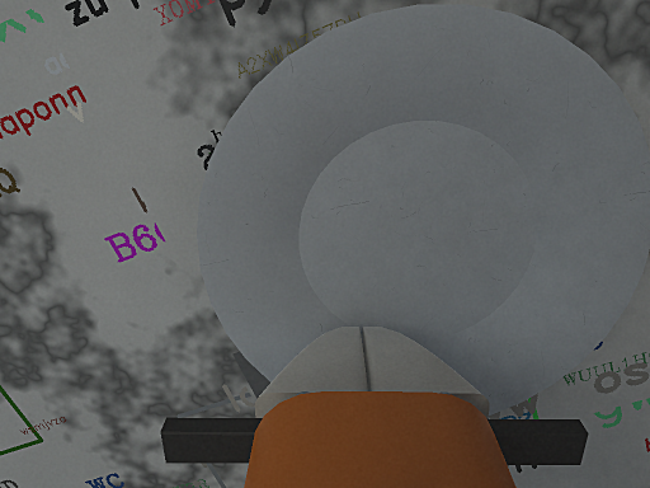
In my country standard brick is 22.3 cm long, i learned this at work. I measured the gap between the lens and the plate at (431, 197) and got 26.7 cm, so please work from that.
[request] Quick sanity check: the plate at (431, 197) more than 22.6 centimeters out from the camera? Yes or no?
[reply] yes
